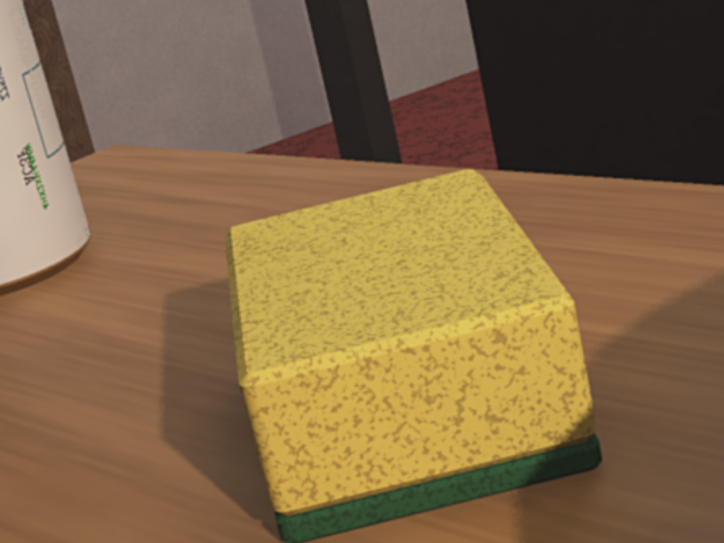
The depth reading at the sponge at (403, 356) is 11.5 inches.
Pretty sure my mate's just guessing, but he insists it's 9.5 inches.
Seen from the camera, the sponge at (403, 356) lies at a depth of 11.5 inches.
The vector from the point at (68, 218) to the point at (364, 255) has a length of 7.6 inches.
